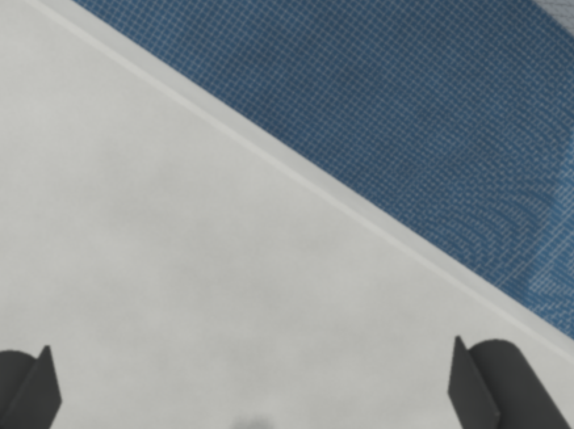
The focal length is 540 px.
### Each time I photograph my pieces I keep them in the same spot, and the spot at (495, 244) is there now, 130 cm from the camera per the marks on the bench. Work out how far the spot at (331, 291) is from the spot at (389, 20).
97 cm

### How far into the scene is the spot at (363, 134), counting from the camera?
117 cm.

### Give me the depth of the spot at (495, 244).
That's given as 130 cm.

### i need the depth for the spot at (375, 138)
117 cm from the camera.

